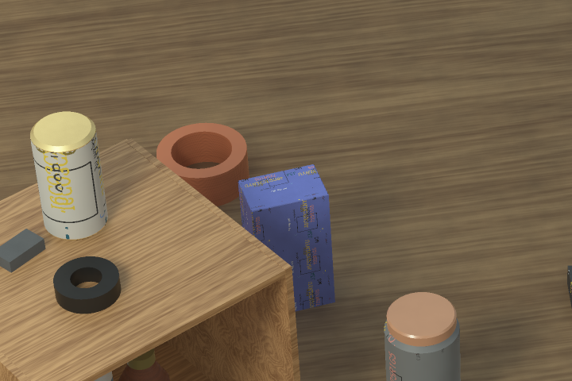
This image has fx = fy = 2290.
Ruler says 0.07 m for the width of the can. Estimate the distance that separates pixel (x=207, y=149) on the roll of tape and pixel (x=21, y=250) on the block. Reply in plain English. From pixel (x=207, y=149) on the roll of tape to pixel (x=21, y=250) on the block it is 0.65 m.
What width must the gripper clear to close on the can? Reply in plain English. The true width of the can is 0.07 m.
